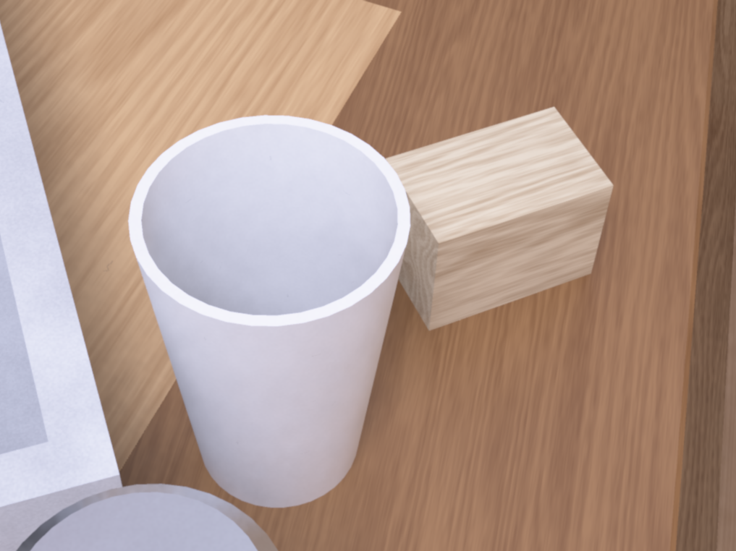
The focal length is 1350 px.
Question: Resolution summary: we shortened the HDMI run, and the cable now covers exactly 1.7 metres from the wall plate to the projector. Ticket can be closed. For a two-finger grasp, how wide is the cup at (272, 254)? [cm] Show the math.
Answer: Depth ≈ 32.9 cm
Endpoints: (165, 344), (400, 267)
Apparent span = √((400 − 165)² + (344 − 267)²) = 247 px
True span = depth × apparent span ÷ focal length = 32.9 × 247 ÷ 1350 = 6.0 cm
